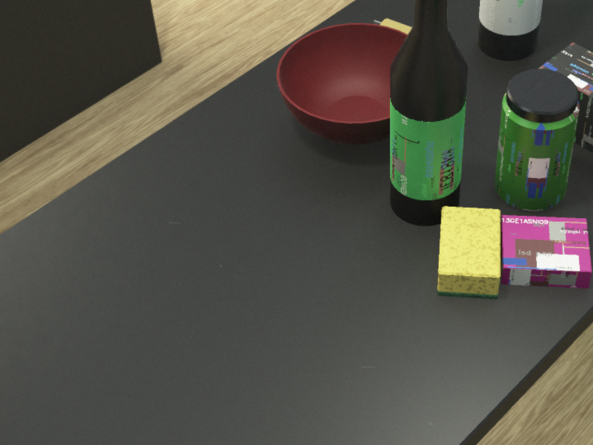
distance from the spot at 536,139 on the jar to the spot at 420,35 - 17.5 cm
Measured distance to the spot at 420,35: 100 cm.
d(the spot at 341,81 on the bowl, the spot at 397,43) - 8.3 cm
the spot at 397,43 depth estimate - 128 cm
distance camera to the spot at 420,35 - 100 cm
